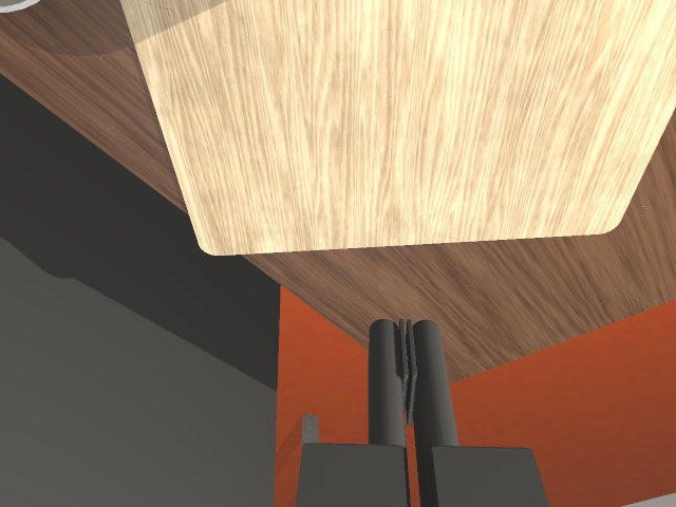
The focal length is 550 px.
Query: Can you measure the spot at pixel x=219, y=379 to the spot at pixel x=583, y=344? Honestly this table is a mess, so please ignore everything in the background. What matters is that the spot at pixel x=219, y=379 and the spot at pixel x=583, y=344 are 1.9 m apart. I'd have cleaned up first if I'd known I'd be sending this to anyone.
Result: No need to estimate: it's 1.9 m.
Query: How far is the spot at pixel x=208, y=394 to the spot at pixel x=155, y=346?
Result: It comes to 0.1 m.
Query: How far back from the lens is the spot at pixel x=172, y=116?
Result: The camera is 0.378 m from the spot at pixel x=172, y=116.
